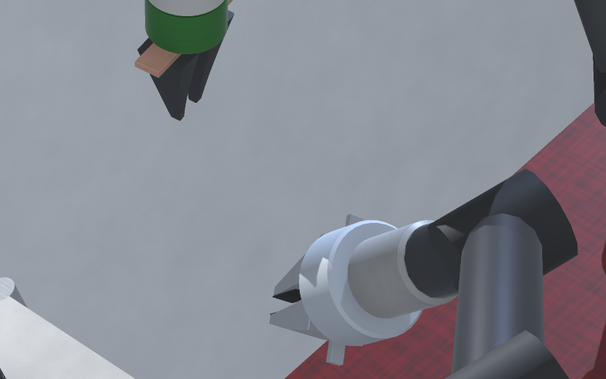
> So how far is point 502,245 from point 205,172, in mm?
713mm
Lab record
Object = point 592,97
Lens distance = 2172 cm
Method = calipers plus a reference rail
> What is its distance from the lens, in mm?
About 2172mm, going by the photo. Is 2172 cm a typo?
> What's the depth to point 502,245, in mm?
Maybe 1139mm.
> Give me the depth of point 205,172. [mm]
Somewhere near 1822mm.
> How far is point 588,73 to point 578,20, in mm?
About 75mm.
